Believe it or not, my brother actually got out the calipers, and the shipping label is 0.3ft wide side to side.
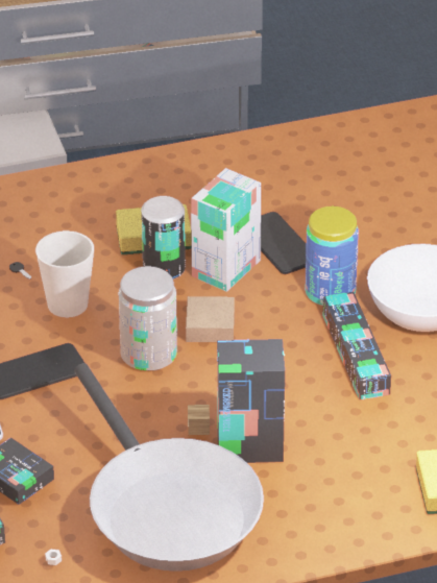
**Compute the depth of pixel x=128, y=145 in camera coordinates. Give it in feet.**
18.7ft

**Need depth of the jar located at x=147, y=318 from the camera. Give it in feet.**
12.4ft

